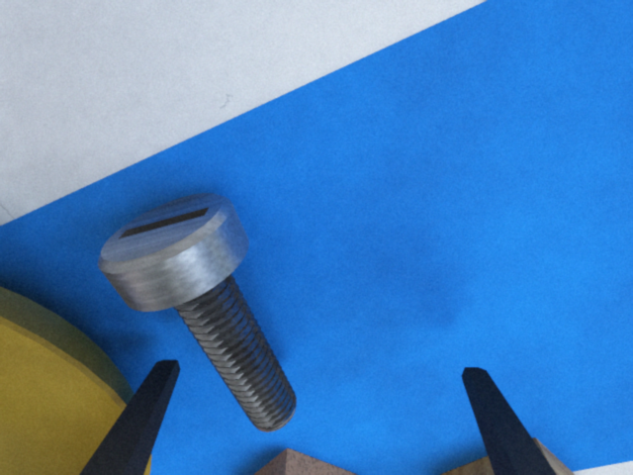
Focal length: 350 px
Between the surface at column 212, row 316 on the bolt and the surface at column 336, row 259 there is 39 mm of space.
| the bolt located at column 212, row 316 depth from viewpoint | 87 mm |
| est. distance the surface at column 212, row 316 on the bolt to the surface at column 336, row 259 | 39 mm |
